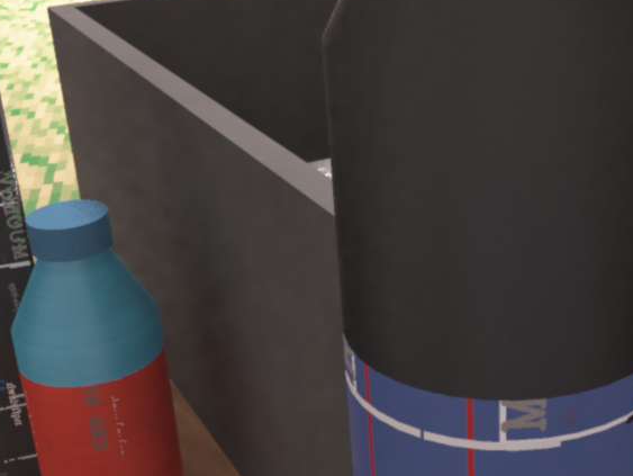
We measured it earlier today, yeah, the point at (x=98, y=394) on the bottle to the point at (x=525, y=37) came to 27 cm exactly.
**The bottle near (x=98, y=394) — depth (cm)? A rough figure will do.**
45 cm

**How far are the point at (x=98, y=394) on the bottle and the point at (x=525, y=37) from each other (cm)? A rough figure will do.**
27 cm

